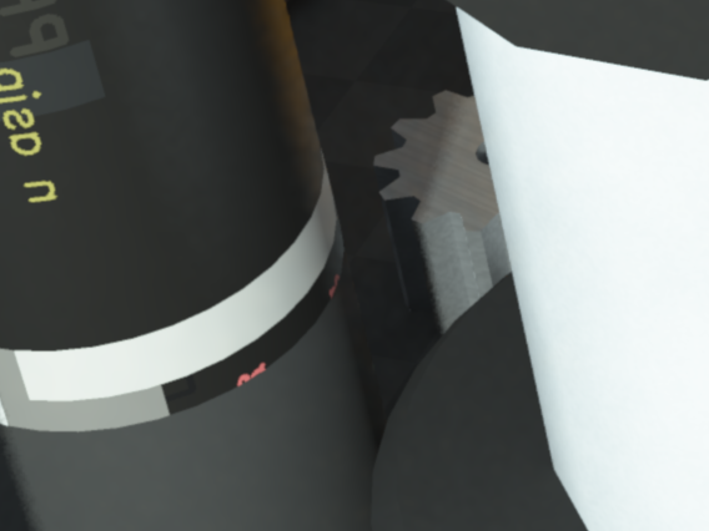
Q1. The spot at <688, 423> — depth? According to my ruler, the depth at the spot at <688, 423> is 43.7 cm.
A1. 43.7 cm

